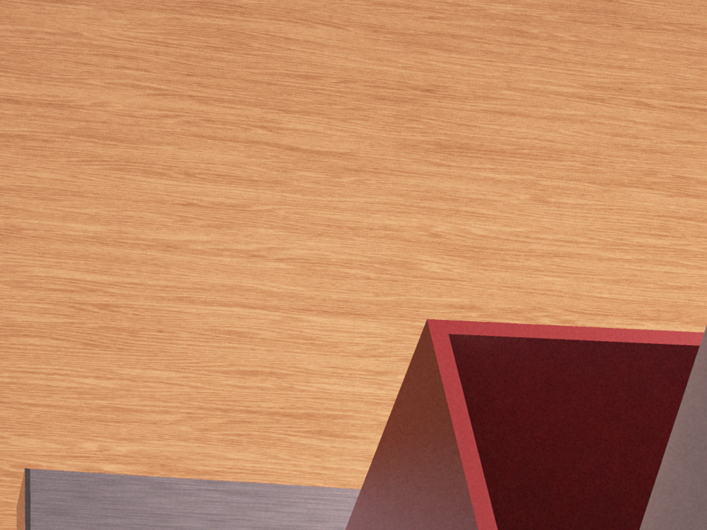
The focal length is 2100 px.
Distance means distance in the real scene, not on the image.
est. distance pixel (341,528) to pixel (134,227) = 57.3 inches
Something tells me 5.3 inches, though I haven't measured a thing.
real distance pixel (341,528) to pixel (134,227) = 57.3 inches
